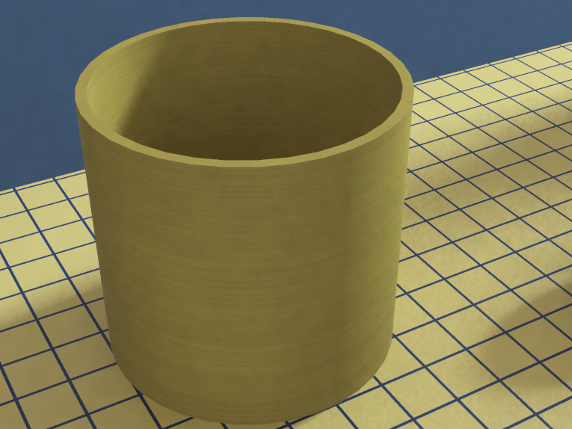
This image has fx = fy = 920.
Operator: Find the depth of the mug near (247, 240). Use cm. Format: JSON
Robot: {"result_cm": 21.7}
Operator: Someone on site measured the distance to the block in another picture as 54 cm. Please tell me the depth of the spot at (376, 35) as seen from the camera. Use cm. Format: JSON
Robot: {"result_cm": 84.7}
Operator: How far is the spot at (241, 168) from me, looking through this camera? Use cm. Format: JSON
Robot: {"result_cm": 20.6}
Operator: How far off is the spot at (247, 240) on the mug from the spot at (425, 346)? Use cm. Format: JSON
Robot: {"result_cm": 8.7}
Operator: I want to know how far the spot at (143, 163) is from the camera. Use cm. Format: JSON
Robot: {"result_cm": 21.3}
